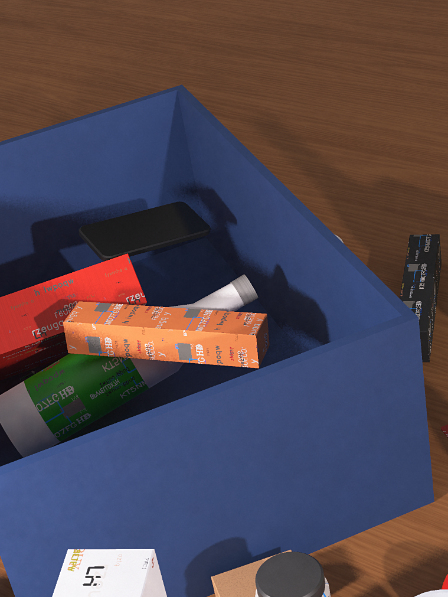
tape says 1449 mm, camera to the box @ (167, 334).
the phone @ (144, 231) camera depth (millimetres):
1661
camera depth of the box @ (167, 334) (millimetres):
1449
